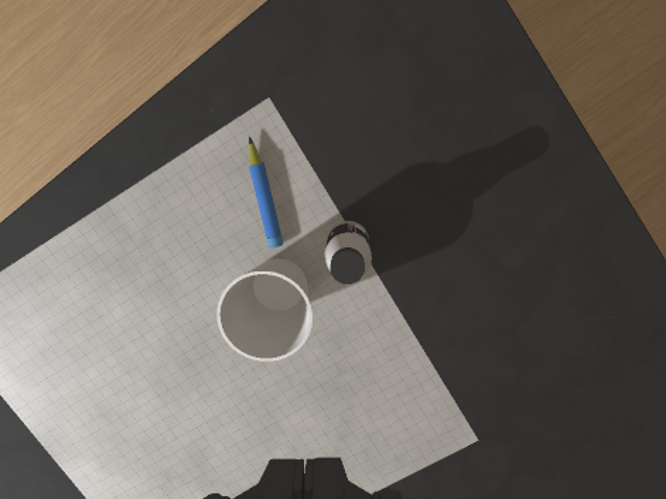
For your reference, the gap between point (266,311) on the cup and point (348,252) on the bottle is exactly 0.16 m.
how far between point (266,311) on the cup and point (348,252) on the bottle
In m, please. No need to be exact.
0.16 m.
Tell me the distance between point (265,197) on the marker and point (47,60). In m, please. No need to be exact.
0.87 m.
